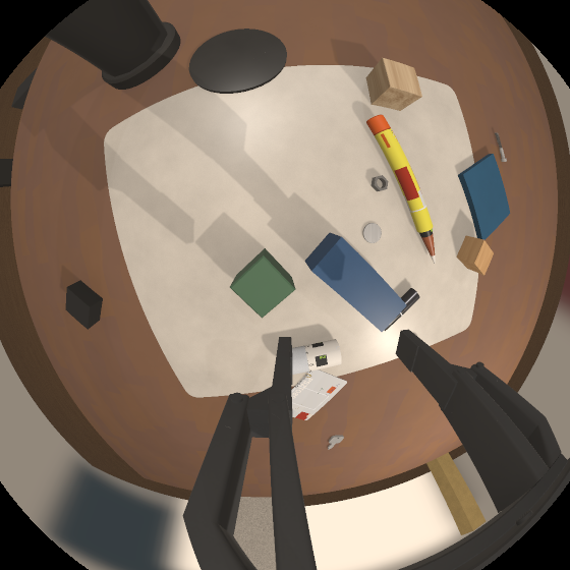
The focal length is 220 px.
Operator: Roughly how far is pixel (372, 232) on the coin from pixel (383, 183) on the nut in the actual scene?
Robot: 0.046m
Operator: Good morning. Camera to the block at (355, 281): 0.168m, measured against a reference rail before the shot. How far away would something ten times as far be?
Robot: 1.68m
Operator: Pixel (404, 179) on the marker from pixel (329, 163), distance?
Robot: 0.072m
